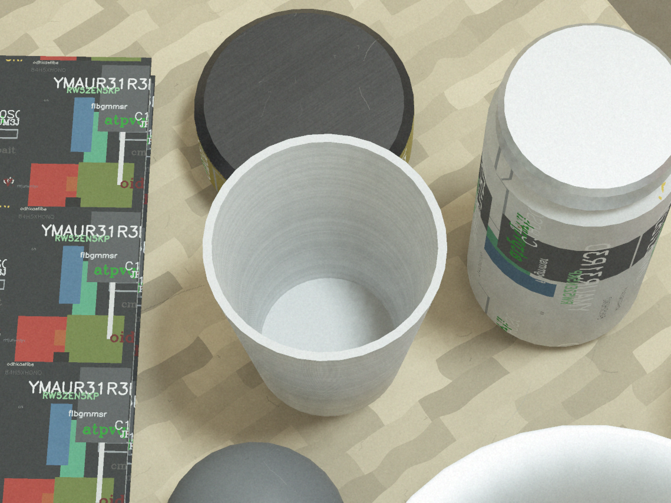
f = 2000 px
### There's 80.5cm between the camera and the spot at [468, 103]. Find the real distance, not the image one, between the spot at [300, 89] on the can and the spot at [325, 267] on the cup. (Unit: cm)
6.9cm

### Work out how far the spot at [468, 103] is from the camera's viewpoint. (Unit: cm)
80.5cm

